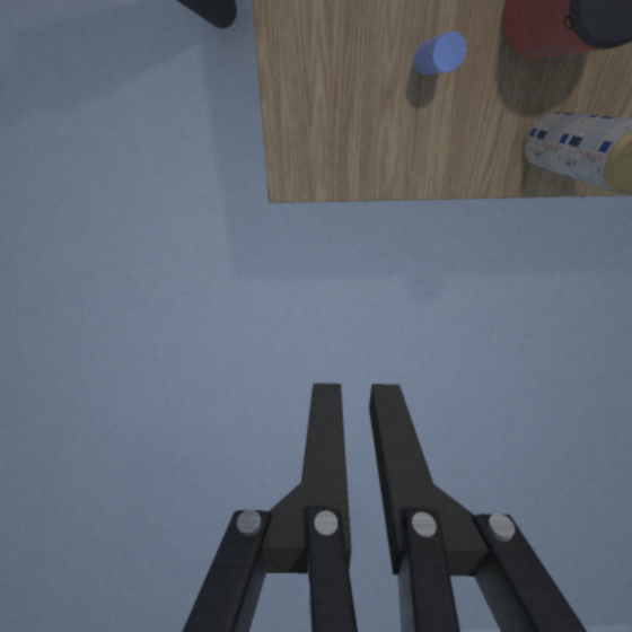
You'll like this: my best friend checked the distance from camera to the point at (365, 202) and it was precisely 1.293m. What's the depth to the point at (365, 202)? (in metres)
1.293m

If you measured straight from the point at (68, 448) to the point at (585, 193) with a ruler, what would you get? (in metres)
about 2.349m

